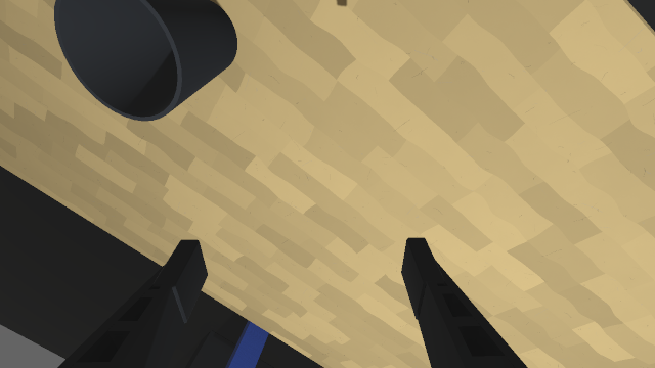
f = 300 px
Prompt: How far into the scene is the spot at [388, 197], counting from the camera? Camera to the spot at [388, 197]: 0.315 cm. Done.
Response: It looks closer to 0.315 m, so I'd double-check that 0.315 cm.

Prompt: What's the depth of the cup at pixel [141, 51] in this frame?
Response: 0.24 m

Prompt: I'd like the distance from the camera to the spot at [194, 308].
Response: 2.128 m

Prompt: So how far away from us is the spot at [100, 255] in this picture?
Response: 2.029 m

